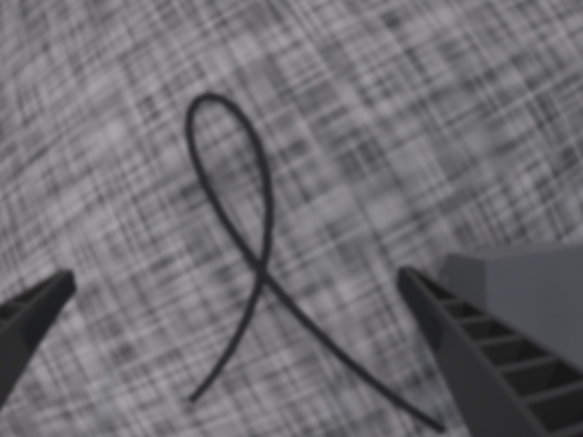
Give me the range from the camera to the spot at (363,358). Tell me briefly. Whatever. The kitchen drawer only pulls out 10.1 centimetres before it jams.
Looks like 17.3 centimetres.

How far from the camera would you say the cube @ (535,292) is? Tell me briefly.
About 12.2 centimetres from the camera.

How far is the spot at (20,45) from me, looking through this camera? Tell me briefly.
19.9 centimetres.

